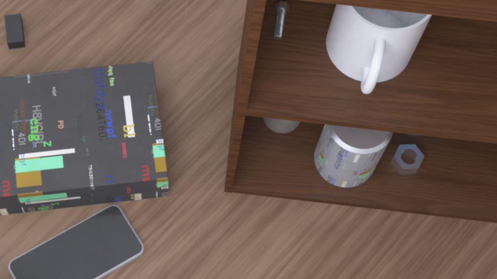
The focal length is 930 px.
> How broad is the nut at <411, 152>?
That'd be about 3.2 centimeters.
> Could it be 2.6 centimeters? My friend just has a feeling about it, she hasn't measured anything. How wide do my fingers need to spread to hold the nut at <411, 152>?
The nut at <411, 152>: about 3.2 centimeters.
